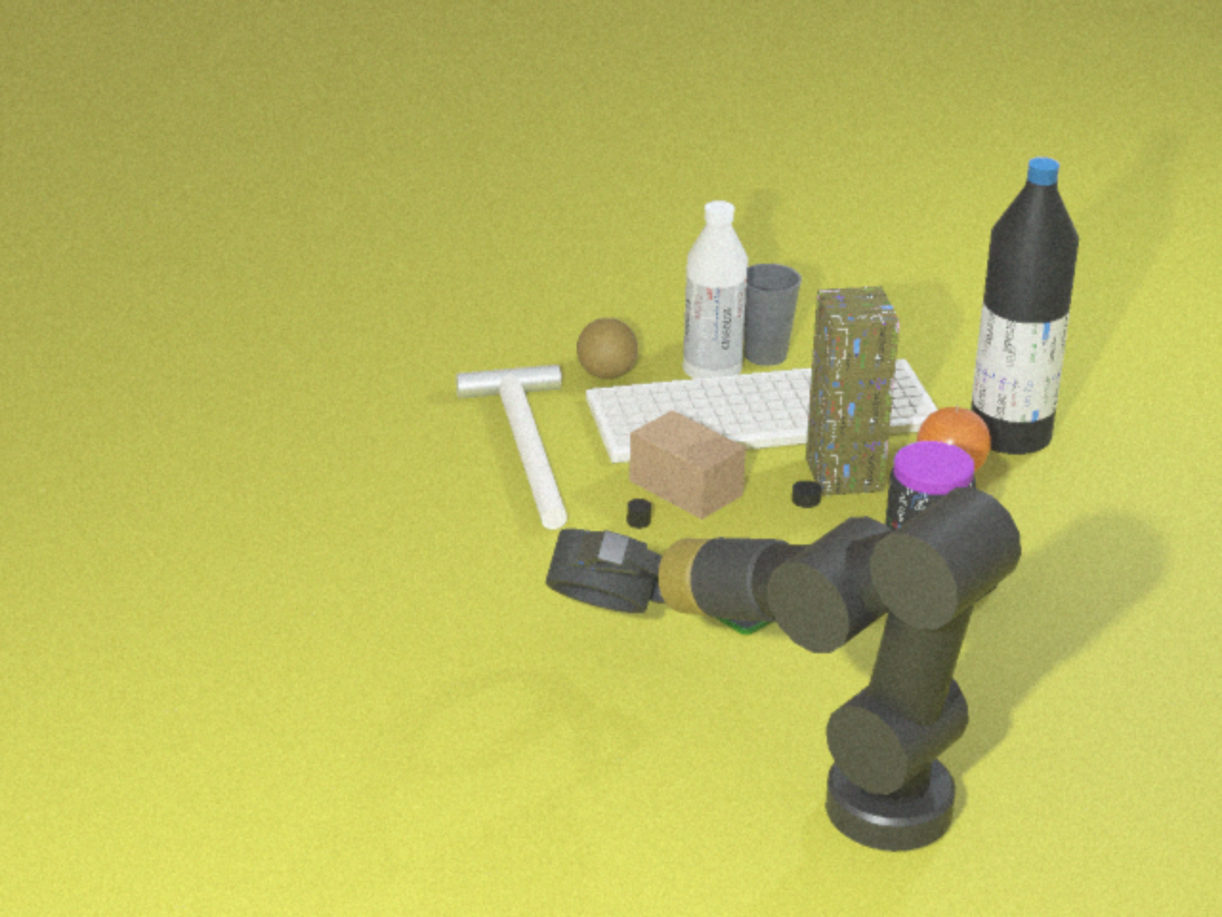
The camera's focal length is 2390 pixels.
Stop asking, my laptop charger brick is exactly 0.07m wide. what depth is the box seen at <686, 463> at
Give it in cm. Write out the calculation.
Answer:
True size ≈ 8.3 cm
Edge pixels: (668, 499), (705, 426)
Apparent size = √((705 - 668)² + (499 - 426)²) = 82 px
Distance from the camera = focal length · true size / apparent size = 2390 · 8.3 / 82 = 241.9 cm
